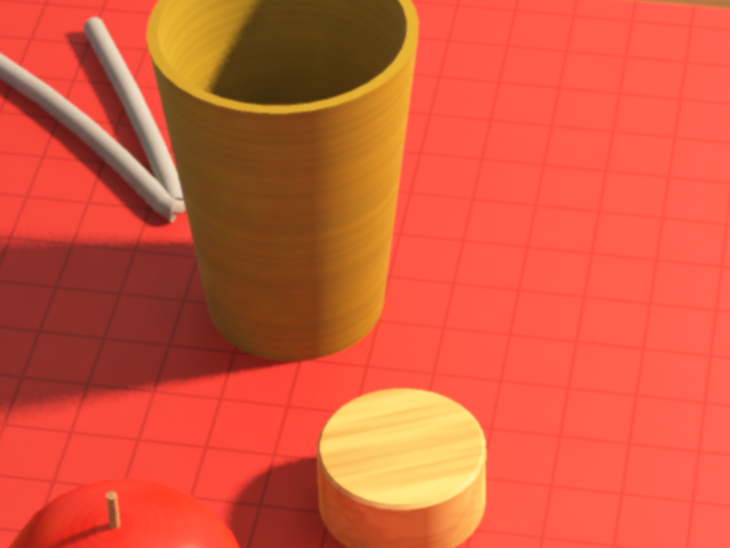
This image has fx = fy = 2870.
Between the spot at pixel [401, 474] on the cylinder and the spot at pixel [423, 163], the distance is 15.1 cm.
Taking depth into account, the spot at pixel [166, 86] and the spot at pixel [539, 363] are 13.5 cm apart.
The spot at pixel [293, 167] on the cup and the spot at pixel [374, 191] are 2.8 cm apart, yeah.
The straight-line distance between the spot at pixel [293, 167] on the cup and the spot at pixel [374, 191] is 2.8 cm.
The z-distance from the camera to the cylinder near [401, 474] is 66.7 cm.
